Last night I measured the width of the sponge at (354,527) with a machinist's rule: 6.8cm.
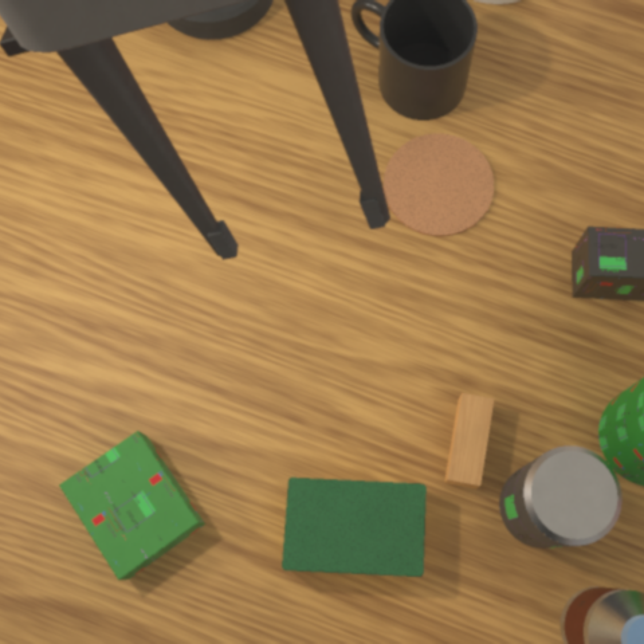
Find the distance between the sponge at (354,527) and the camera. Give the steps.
Actual size: about 6.8 cm (given)
Opposite edges: (352, 573), (356, 481)
Size in pixels = sqrt((356 - 352)^2 + (573 - 481)^2) = 92 px
Focal length: about 860 px
Distance from the camera = focal length * actual size / size in pixels = 860 * 6.8 / 92 = 63.6 cm
